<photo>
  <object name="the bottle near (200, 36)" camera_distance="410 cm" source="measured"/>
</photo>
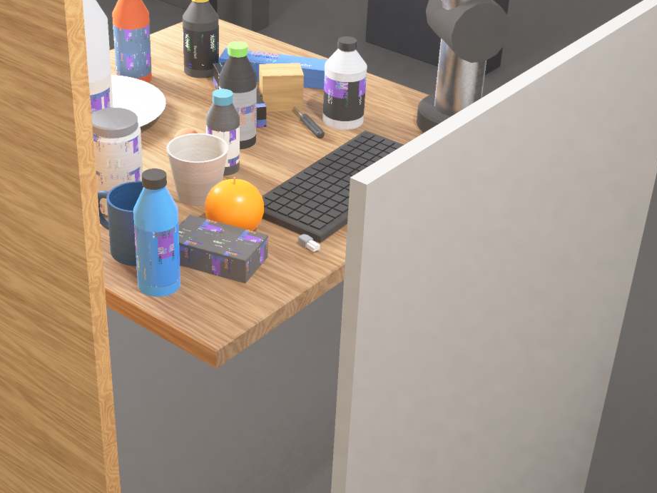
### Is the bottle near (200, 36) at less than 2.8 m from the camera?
No

